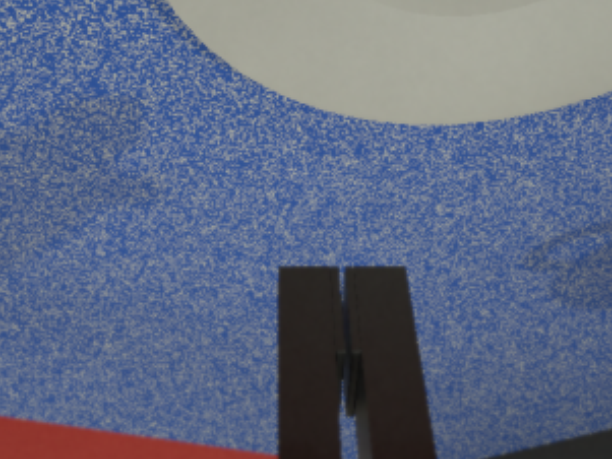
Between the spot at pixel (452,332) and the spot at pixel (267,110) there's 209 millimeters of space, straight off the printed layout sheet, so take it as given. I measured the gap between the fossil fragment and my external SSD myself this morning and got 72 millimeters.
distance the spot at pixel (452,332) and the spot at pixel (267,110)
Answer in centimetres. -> 20.9 centimetres
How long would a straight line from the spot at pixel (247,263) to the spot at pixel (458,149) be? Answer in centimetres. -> 10.7 centimetres
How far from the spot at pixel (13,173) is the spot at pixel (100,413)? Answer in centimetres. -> 29.6 centimetres
